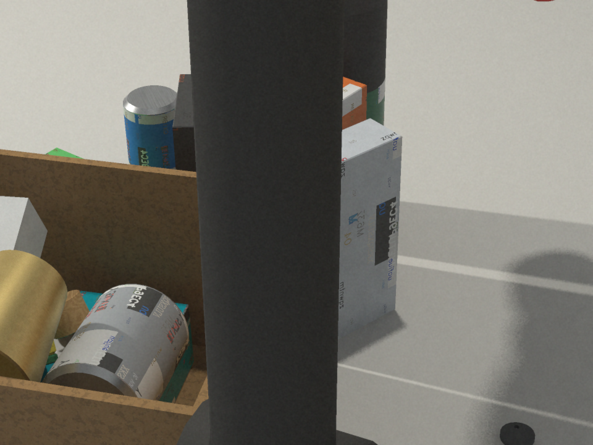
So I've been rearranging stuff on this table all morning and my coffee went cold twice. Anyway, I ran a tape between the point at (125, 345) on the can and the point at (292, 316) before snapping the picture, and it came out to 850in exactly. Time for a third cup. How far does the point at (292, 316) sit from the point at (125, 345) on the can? 850in can't be right. It looks like about 11.4in.
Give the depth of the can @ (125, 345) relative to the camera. 32.4in
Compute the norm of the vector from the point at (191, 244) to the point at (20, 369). 9.6in
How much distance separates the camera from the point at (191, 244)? 38.5in
